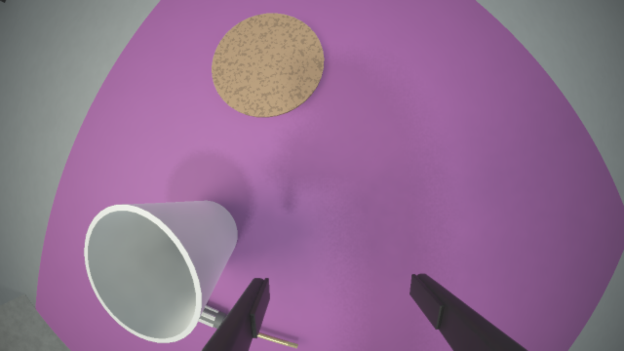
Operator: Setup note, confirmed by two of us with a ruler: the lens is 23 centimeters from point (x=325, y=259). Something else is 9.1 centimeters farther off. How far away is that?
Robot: 32.1 centimeters
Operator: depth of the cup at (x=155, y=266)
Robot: 17.6 centimeters
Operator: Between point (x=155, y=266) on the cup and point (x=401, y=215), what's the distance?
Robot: 21.1 centimeters
